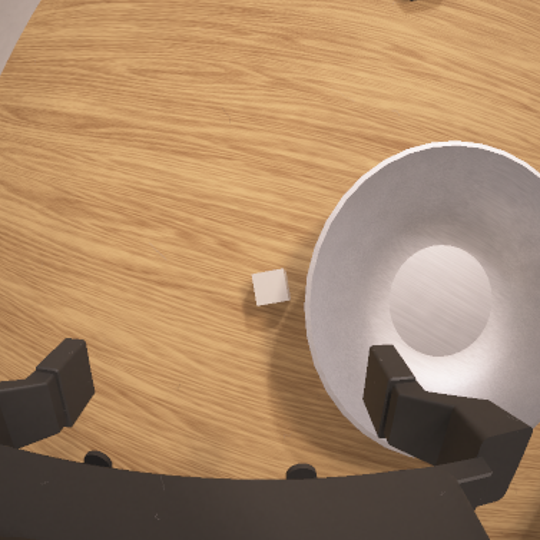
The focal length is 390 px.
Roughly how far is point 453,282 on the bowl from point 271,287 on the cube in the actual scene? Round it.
That's roughly 13 cm.
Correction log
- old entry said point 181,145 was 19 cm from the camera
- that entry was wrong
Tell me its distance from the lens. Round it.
Depth: 30 cm.
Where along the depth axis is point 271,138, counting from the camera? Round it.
About 29 cm.
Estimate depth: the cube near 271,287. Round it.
It's 26 cm away.
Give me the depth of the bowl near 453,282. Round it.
Somewhere near 26 cm.
